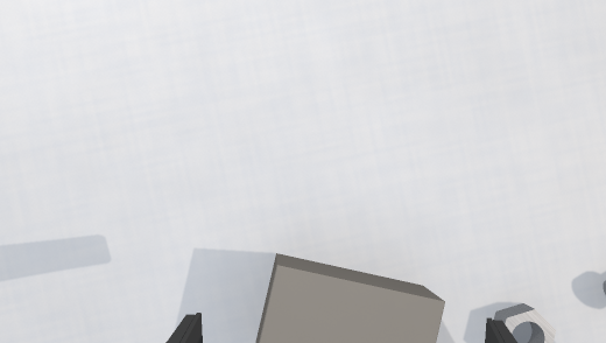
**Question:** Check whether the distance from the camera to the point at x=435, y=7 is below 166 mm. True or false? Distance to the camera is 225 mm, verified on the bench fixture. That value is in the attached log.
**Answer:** False.

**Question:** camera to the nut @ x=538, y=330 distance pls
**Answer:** 219 mm from the camera.

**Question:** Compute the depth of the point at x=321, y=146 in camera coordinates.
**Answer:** 222 mm.

